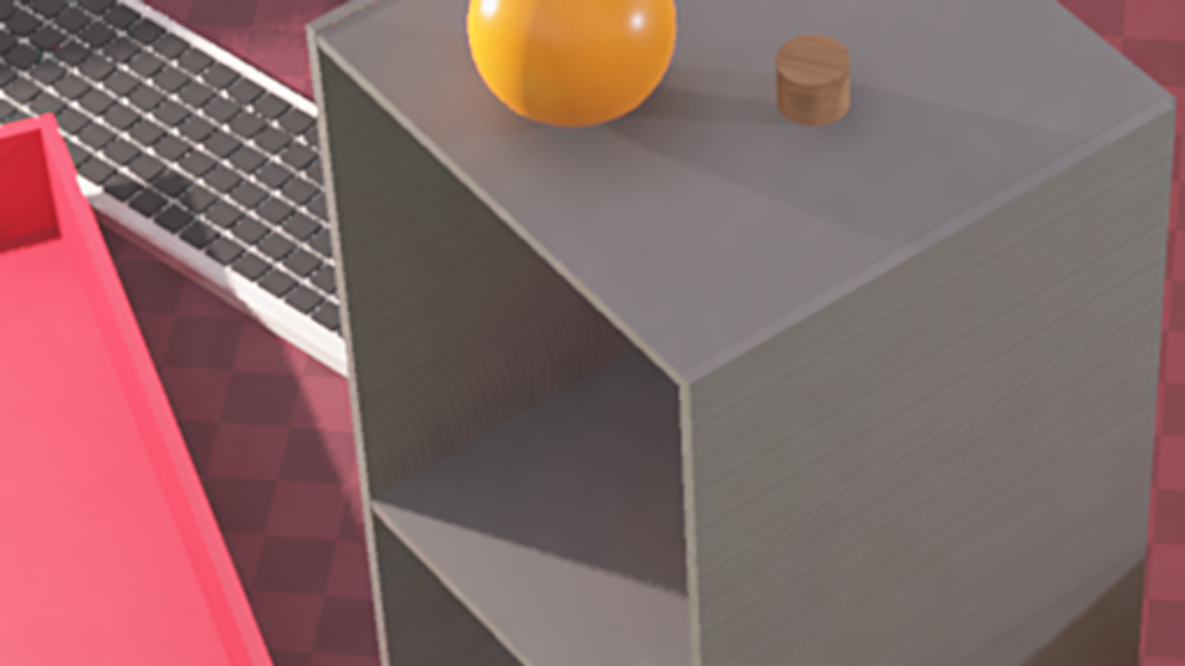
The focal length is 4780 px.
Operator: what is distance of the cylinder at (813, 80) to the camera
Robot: 1.79 m
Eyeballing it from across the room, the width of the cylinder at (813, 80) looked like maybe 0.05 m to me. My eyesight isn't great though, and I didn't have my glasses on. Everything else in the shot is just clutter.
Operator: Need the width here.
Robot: 0.03 m
